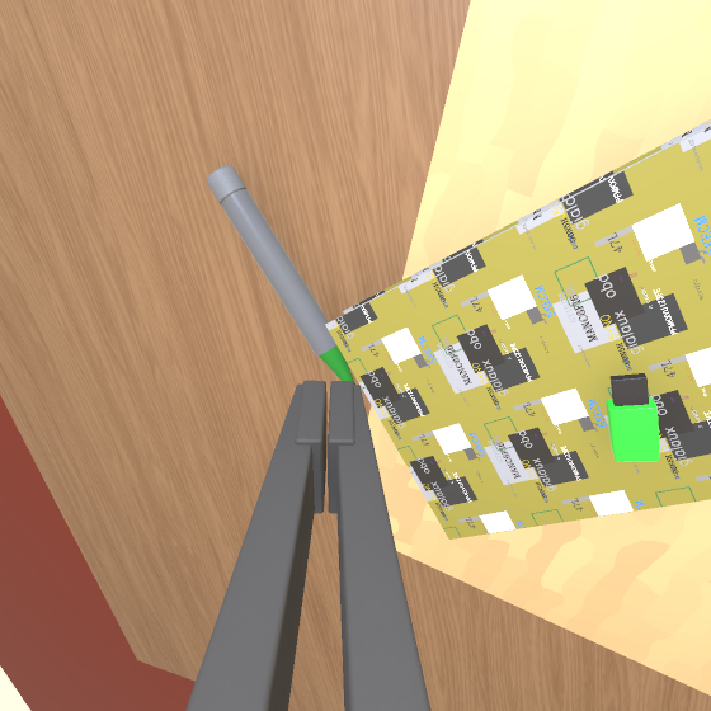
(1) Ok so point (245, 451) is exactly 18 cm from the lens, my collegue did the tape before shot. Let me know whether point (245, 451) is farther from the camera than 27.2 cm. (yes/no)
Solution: no
